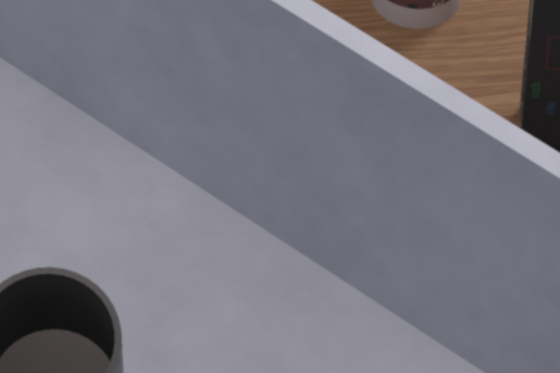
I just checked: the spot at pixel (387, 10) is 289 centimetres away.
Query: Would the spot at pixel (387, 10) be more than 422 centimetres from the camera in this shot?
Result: no
